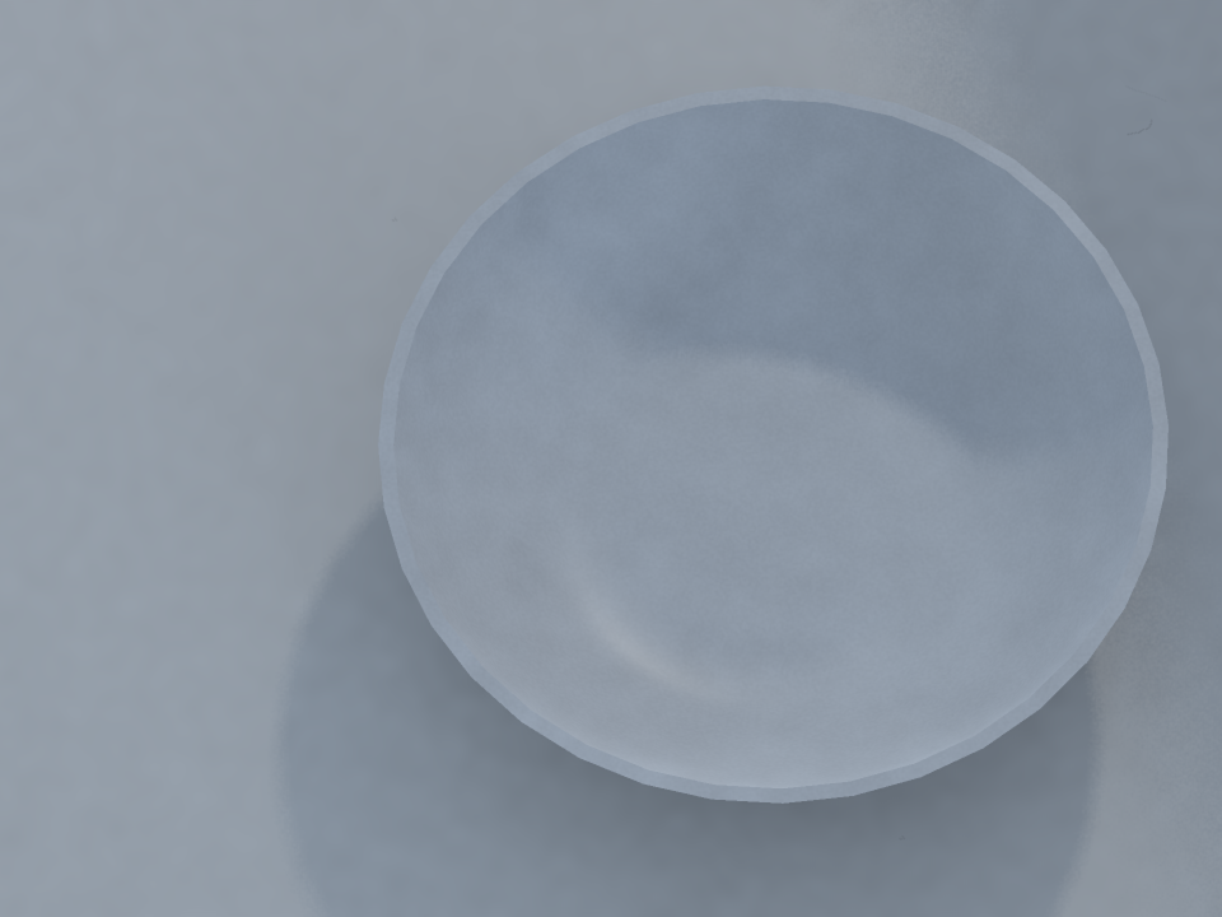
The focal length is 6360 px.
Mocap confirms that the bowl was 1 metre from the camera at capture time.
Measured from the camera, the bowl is 1 metre away.
